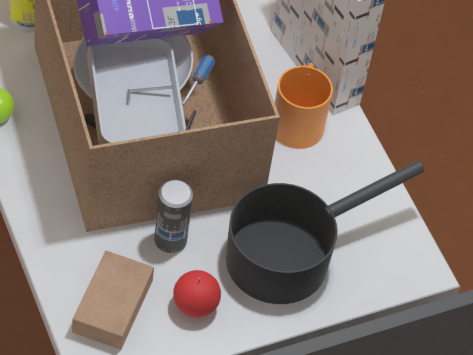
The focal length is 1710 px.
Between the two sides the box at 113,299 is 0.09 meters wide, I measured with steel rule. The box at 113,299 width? 0.09 meters.
